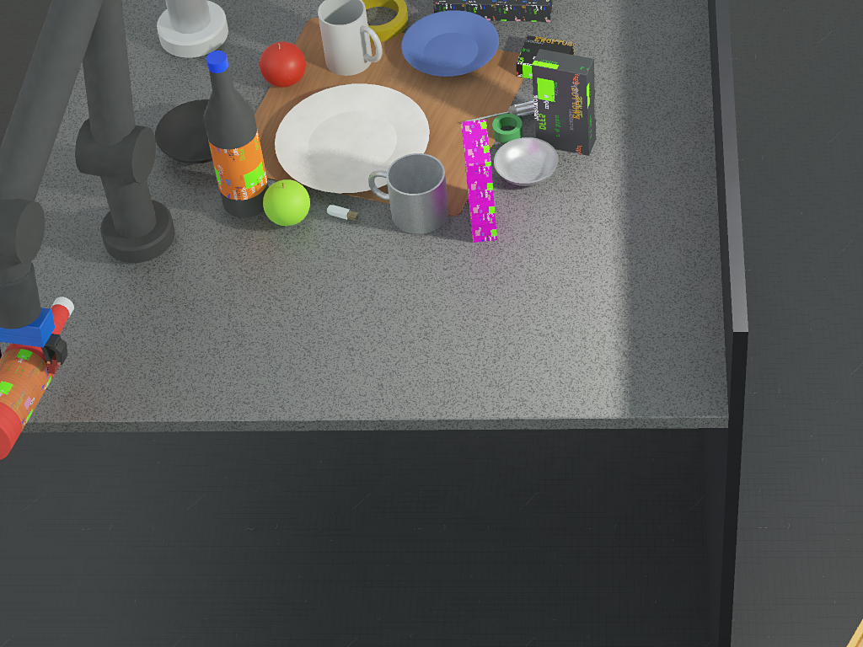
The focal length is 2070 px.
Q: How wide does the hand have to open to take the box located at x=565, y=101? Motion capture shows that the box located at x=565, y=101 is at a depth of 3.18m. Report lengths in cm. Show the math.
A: Depth ≈ 318.0 cm (your figure)
Edge pixels: (533, 103), (594, 101)
Size in pixels = √((594 - 533)² + (103 - 101)²) = 61 px
Actual size = depth · size in pixels / focal length = 318.0 · 61 / 2070 = 9.4 cm
